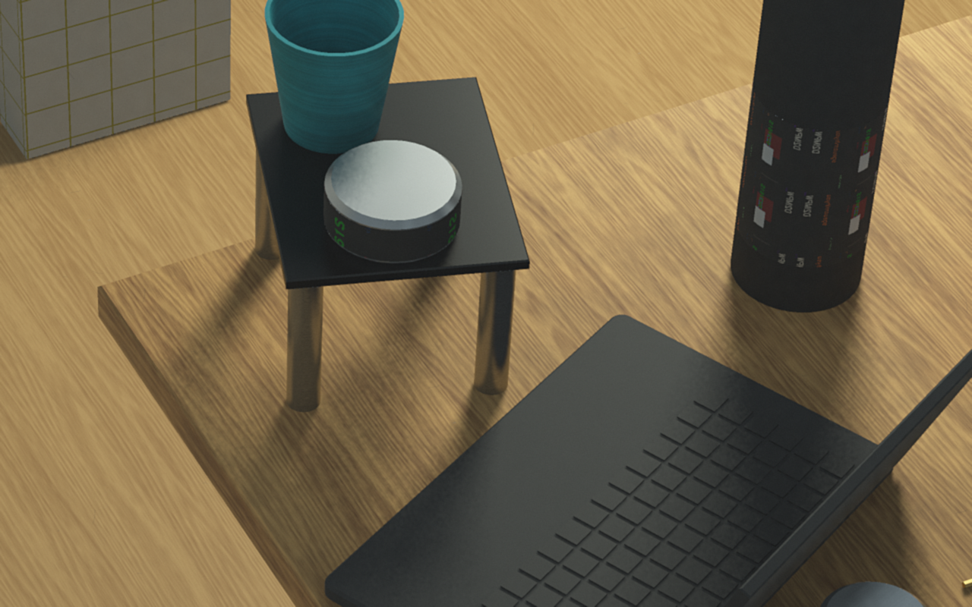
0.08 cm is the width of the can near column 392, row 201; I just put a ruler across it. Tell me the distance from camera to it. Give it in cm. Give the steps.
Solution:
0.08 cm can't be right, so I'll go by the picture.
Physical size: about 8.4 cm
Edges: (323, 201), (461, 201)
Size in pixels = 461 - 323 = 138 px
Focal length: about 3600 px
Distance = focal length * physical size / size in pixels = 3600 * 8.4 / 138 = 219.1 cm
